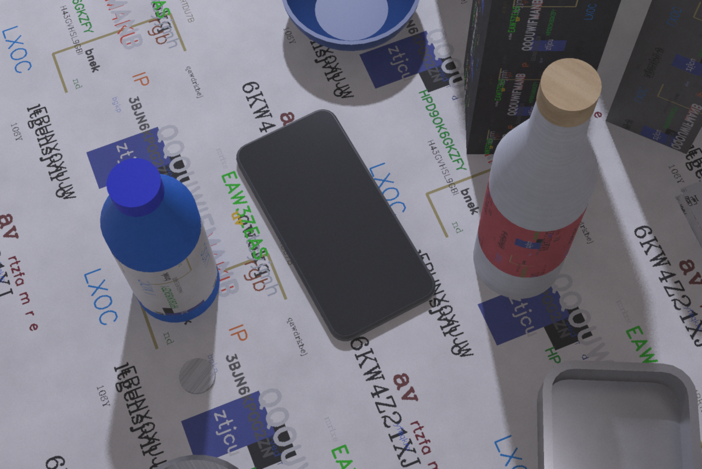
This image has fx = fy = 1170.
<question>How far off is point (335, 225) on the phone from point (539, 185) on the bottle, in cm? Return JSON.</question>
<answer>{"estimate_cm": 19.5}</answer>
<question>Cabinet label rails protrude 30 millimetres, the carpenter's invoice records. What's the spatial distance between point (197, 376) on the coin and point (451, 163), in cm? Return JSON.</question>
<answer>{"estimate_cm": 23}</answer>
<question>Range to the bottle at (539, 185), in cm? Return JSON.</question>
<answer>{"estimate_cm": 63.6}</answer>
